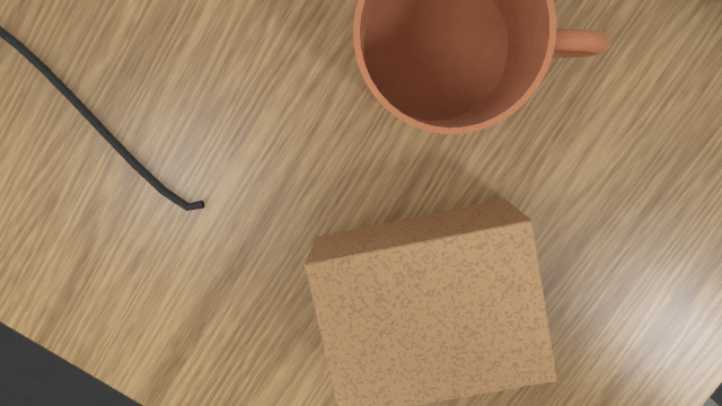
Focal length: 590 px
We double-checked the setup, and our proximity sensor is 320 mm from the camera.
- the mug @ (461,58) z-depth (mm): 346
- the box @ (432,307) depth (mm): 311
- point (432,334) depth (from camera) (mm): 313
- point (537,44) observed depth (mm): 280
